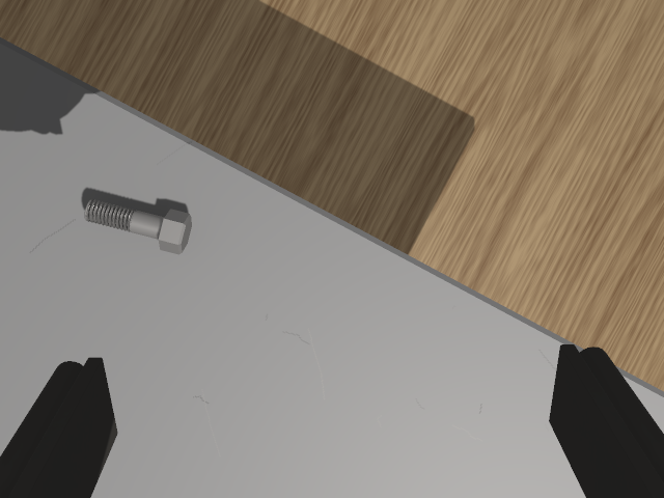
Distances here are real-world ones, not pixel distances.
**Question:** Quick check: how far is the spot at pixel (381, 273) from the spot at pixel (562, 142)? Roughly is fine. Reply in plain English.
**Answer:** It's about 0.9 m.

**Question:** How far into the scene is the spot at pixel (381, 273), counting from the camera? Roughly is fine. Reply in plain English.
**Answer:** Its depth is about 0.23 m.

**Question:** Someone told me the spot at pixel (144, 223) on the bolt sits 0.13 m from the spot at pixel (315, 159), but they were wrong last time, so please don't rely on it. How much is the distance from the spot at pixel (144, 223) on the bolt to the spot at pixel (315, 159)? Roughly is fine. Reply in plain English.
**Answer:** Estimated: 0.82 m.

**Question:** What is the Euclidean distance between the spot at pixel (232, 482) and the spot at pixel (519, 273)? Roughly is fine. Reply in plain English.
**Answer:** 0.87 m

